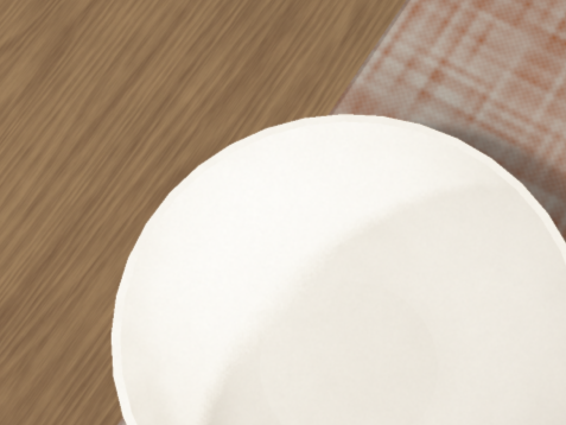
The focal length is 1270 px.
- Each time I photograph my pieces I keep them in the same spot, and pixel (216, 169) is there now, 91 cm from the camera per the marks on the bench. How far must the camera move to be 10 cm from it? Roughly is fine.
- 81 cm
